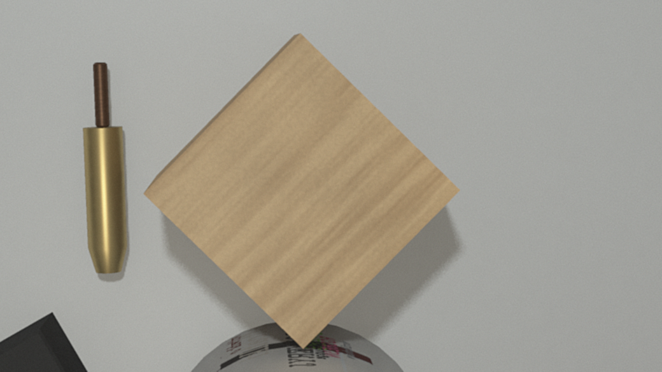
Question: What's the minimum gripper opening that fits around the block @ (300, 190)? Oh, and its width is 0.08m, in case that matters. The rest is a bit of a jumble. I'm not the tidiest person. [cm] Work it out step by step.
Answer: True size = 8.0 cm (given)
There's nothing to calculate: the width is 8.0 cm.
